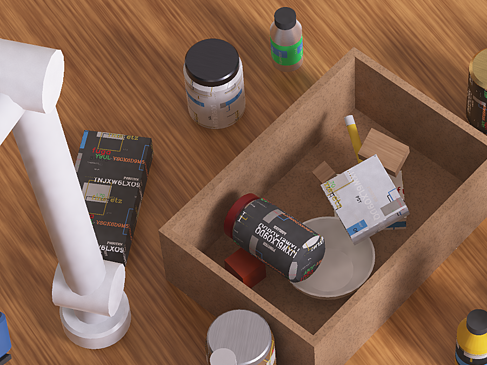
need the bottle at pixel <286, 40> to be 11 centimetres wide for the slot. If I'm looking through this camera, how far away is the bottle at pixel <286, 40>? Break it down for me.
Actual size ≈ 4.3 cm
Endpoints: (270, 40), (301, 38)
Apparent size = √((301 - 270)² + (40 - 38)²) = 31 px
Focal length ≈ 2000 px
Depth = focal length × actual size / apparent size = 2000 × 4.3 / 31 = 277.4 cm
